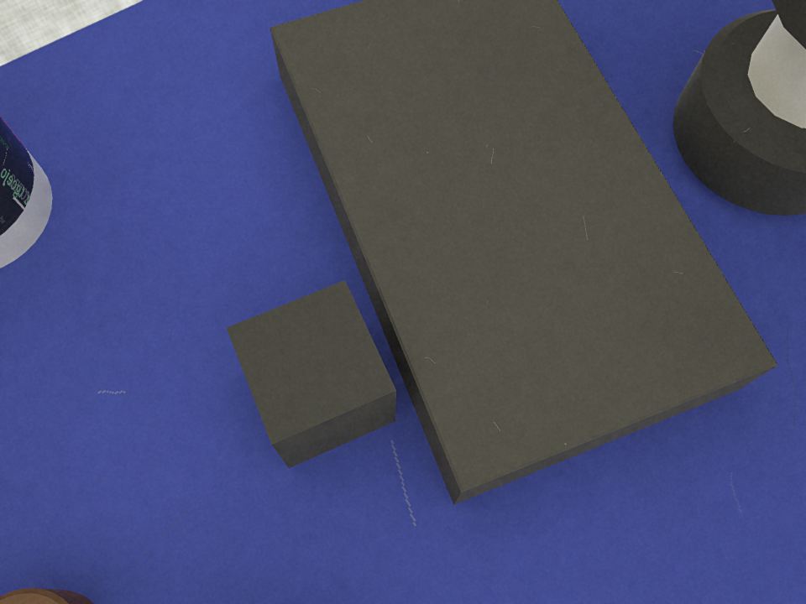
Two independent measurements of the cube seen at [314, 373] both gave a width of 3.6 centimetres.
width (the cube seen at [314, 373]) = 3.6 centimetres
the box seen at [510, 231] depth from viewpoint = 23.3 centimetres
